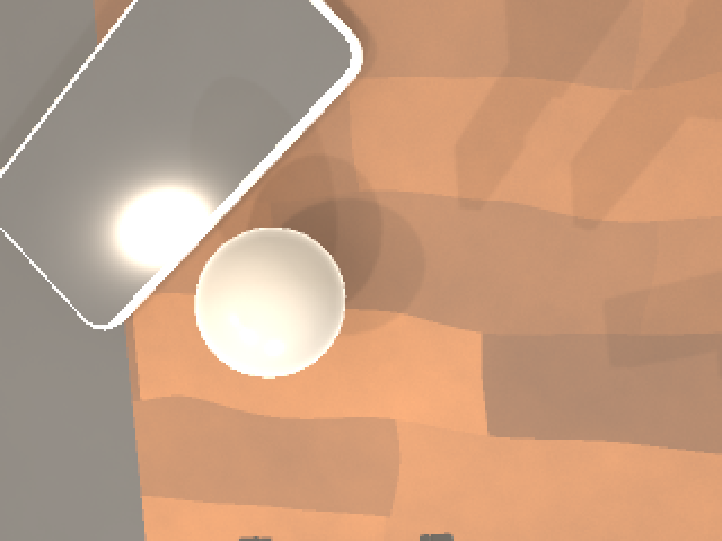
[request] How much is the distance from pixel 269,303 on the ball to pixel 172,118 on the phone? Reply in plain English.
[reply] It comes to 0.082m.
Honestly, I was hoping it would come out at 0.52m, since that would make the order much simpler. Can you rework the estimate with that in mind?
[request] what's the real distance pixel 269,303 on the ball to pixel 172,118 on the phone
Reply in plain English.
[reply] 0.082m or so.
